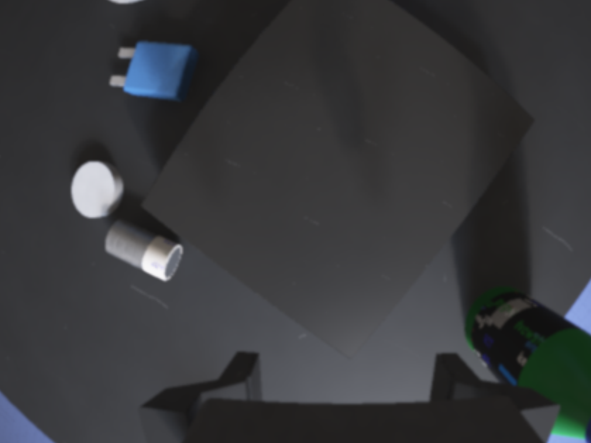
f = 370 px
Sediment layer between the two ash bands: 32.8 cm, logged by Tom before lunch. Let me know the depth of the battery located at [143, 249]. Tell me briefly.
It's about 23.4 cm away.
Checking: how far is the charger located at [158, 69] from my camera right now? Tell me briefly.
The camera is 22.9 cm from the charger located at [158, 69].
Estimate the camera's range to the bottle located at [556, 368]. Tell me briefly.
13.2 cm from the camera.
